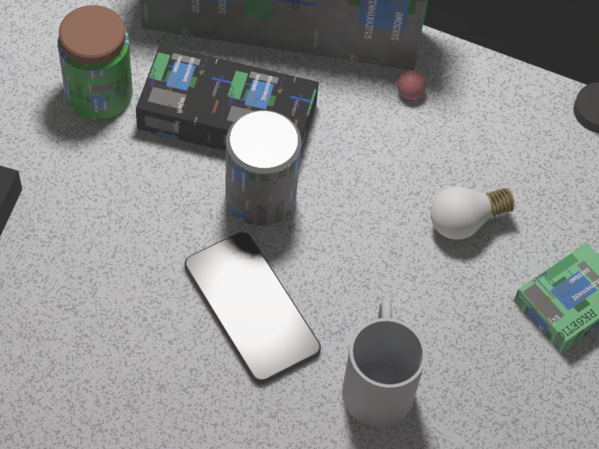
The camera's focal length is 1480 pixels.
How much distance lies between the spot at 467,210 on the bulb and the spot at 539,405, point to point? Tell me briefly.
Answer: About 0.21 metres.
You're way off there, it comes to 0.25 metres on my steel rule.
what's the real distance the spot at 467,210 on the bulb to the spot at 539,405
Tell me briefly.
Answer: 0.25 metres
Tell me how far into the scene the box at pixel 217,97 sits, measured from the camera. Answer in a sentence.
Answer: That's 1.89 metres.
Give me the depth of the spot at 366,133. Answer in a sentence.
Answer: The depth is 1.94 metres.
